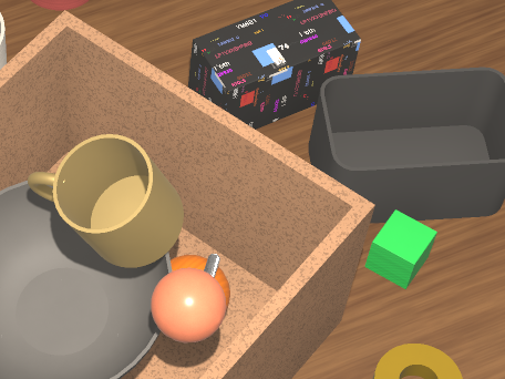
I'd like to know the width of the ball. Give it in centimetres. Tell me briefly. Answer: Something like 5.5 cm.
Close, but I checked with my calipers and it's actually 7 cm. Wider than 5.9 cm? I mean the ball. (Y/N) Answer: Y
